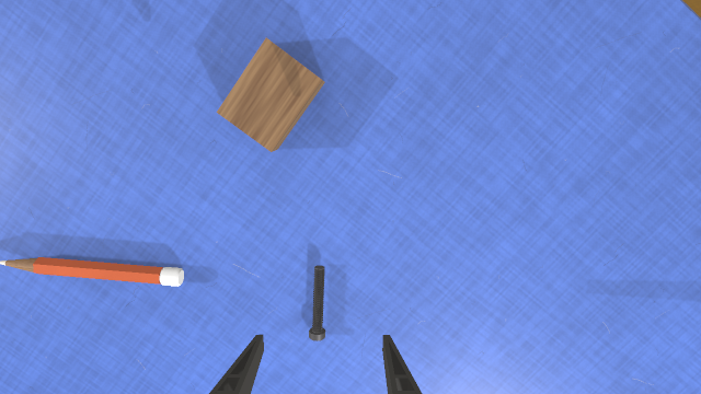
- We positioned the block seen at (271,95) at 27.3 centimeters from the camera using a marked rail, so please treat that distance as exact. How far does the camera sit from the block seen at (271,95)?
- 27.3 centimeters
